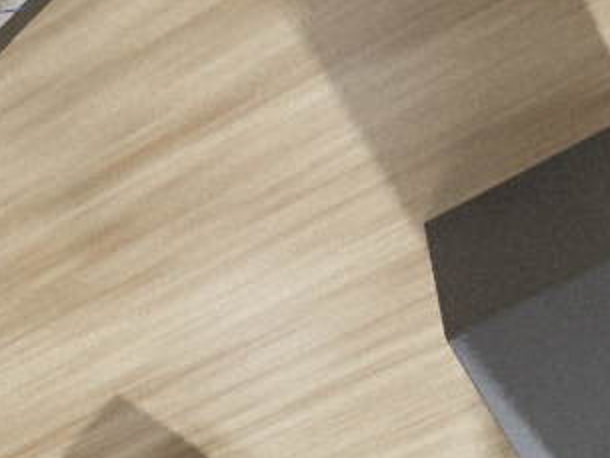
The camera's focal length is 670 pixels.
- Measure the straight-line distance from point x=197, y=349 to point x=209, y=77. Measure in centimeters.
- 5 cm.
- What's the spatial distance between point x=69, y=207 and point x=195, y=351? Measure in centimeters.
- 3.4 cm.
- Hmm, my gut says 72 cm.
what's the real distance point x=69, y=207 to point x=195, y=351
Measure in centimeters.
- 3.4 cm.
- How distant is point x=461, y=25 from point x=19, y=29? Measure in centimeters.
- 6.6 cm.
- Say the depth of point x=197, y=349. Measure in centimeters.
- 12.7 cm.
